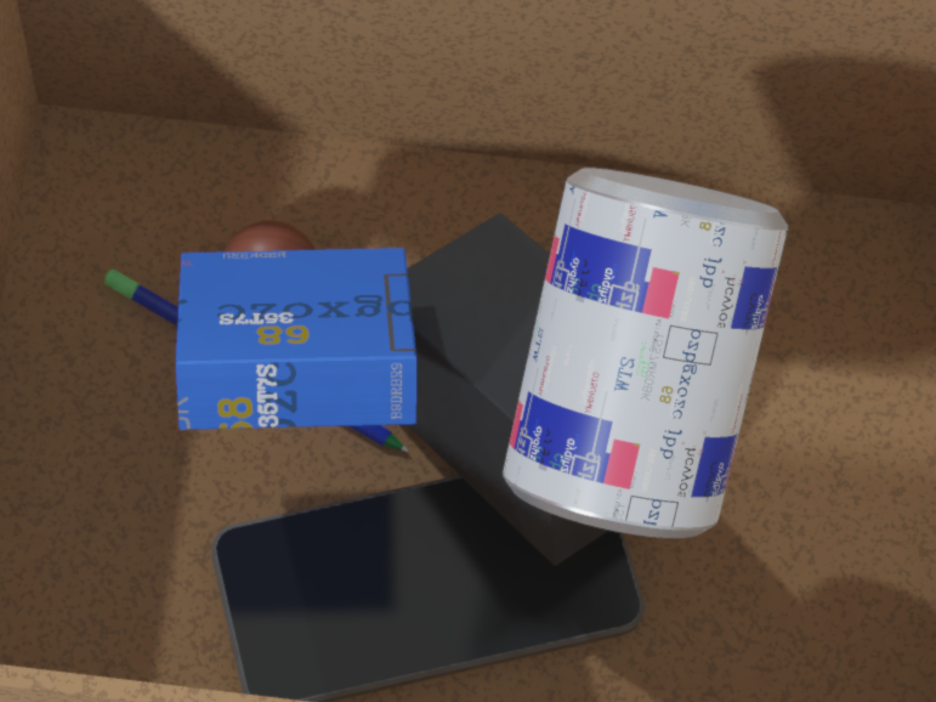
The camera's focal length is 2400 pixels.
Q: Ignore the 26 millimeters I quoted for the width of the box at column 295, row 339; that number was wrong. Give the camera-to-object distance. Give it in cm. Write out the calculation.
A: True size ~ 8.1 cm
Edge pixels: (178, 341), (413, 335)
Size in the image = sqrt((413 - 178)**2 + (341 - 335)**2) = 235 px
Distance from the camera = focal length * true size / size in the image = 2400 * 8.1 / 235 = 82.7 cm
